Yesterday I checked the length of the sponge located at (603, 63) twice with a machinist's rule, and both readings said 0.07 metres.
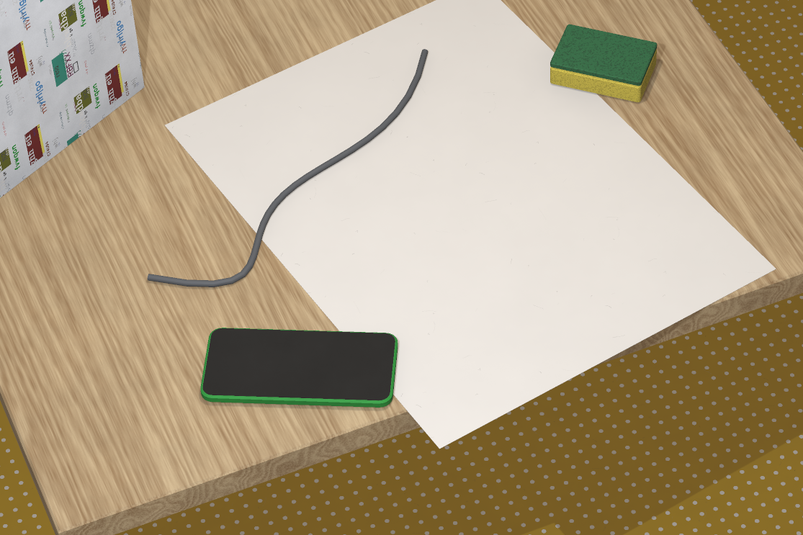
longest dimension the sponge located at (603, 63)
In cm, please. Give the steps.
Physical size ≈ 7.0 cm (your figure)
There's nothing to calculate: the length is 7.0 cm.
